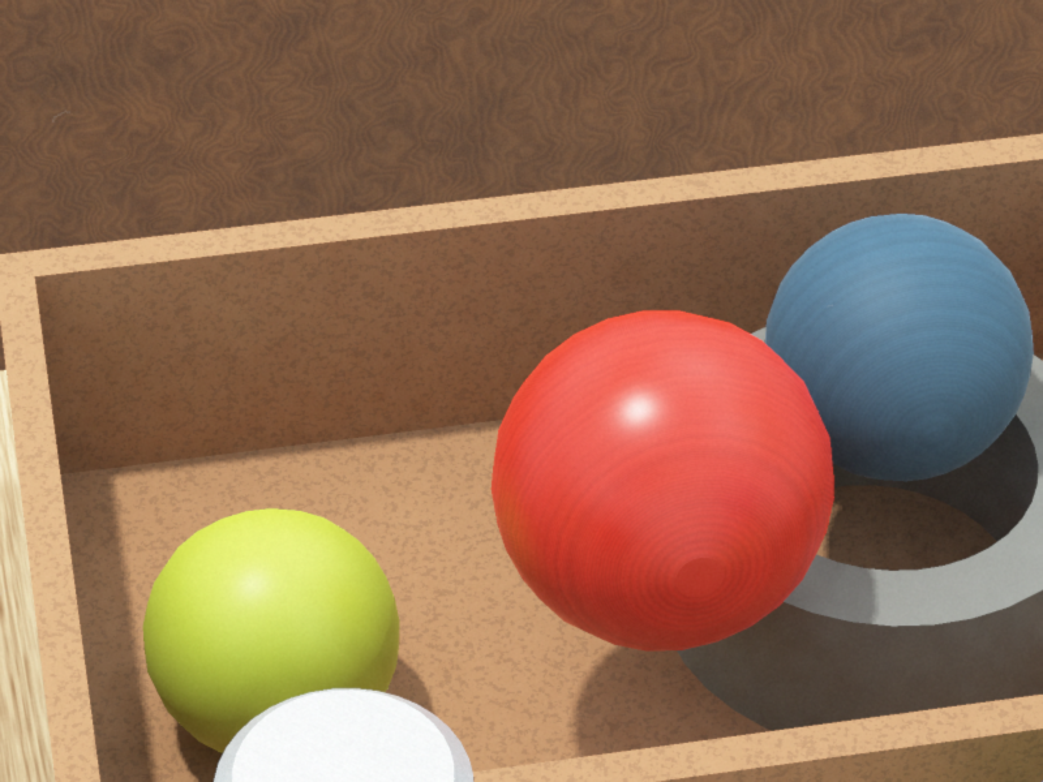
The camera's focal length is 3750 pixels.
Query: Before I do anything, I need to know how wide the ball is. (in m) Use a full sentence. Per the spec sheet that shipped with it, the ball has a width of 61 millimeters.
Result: Edge to edge, the ball spans 0.061 m.
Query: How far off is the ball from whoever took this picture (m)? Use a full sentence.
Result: The depth of the ball is 0.946 m.
